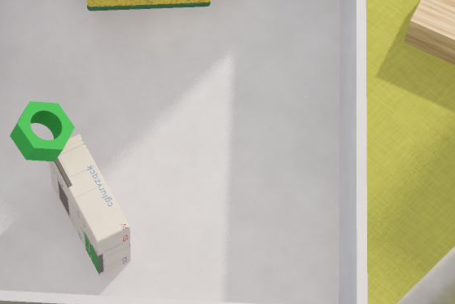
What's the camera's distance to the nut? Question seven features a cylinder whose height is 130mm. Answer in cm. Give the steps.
Actual size ≈ 3.8 cm
Edge pixels: (19, 119), (65, 144)
Size in pixels = √((65 - 19)² + (144 - 119)²) = 52 px
Focal length ≈ 1610 px
Distance = focal length × actual size / size in pixels = 1610 × 3.8 / 52 = 117.7 cm
